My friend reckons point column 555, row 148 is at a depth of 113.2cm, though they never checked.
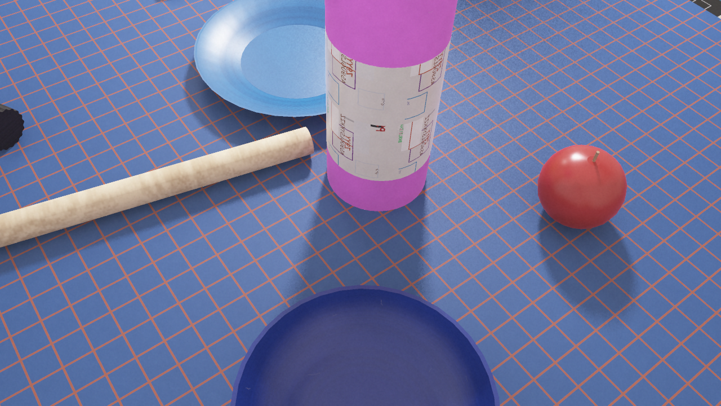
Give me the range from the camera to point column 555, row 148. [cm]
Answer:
59.1cm.
